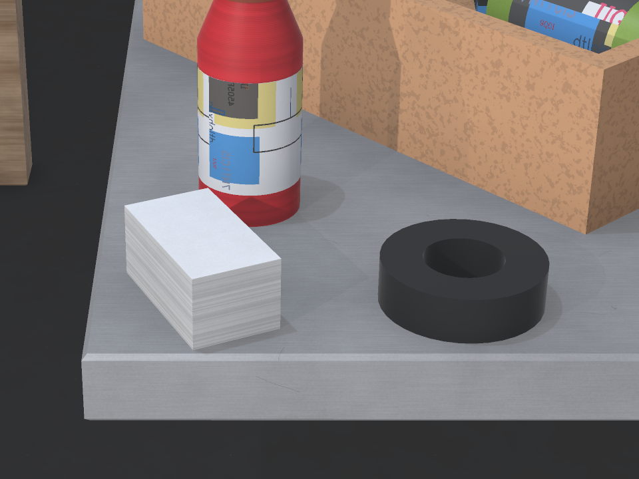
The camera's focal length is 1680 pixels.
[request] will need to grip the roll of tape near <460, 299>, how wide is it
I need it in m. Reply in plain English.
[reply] Looks like 0.063 m.
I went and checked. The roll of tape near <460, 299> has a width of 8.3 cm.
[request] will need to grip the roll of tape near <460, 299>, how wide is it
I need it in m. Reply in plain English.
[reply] Using the given value, 0.083 m.
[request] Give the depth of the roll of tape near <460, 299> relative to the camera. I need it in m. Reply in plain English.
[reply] It's 0.817 m away.
